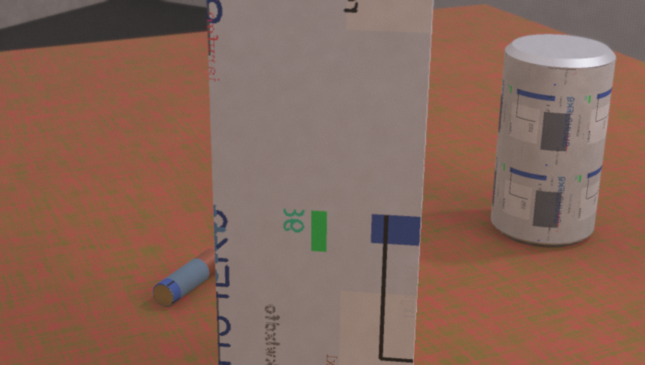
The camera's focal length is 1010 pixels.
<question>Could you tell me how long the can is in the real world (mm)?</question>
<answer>Approx. 133 millimeters.</answer>
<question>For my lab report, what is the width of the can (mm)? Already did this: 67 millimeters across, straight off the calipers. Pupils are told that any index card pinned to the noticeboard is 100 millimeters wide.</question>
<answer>67 millimeters.</answer>
